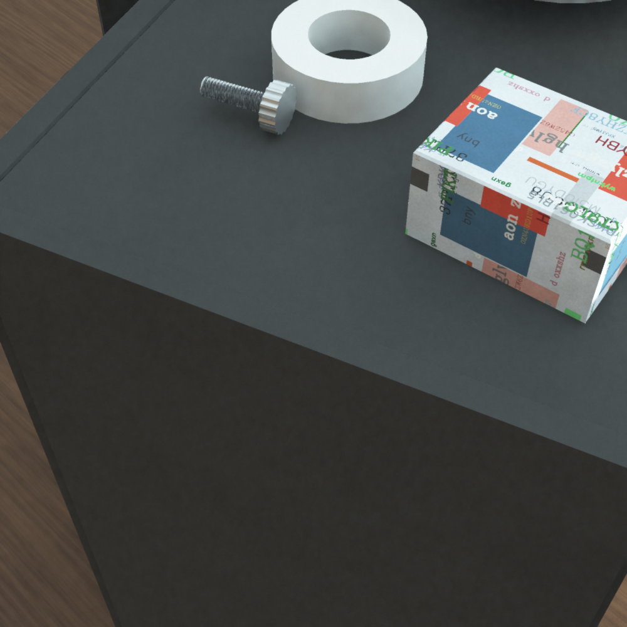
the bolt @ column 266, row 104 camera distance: 14.4in.
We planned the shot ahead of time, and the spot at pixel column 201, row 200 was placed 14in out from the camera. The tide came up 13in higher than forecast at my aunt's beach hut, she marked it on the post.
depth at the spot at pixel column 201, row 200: 14in.
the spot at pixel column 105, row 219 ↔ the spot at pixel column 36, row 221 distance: 0.9in.
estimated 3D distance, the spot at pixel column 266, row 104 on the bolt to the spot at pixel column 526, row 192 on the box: 4.3in.
